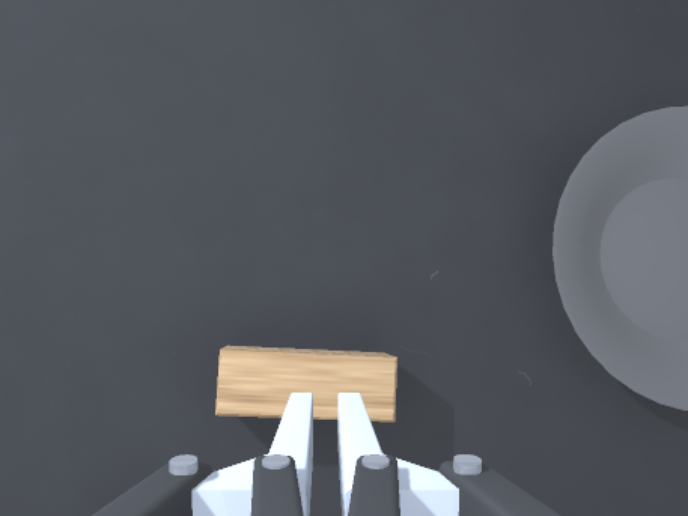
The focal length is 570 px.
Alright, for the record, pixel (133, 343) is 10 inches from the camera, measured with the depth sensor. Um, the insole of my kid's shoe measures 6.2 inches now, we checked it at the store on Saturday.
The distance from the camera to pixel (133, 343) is 10 inches.
